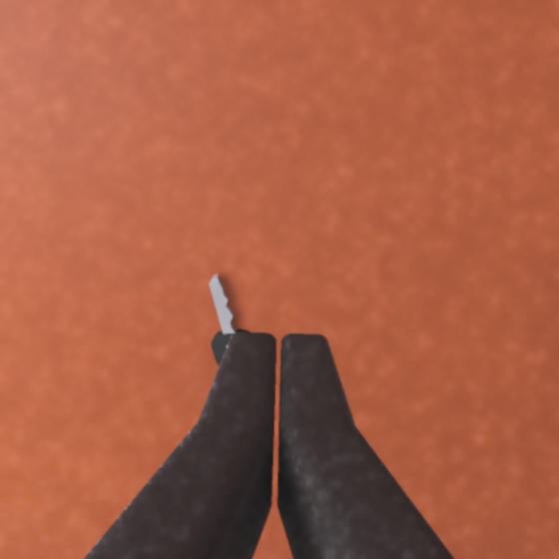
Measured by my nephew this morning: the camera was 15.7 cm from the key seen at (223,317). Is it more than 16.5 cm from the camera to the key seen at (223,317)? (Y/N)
N.

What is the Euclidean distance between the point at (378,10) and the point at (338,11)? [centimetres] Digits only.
1.1

